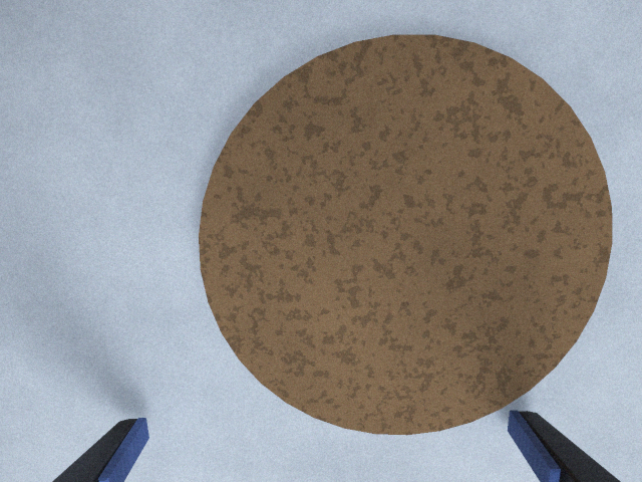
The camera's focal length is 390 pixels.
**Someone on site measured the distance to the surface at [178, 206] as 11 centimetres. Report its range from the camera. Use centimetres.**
11 centimetres

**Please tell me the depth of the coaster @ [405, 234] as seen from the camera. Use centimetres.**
About 10.6 centimetres

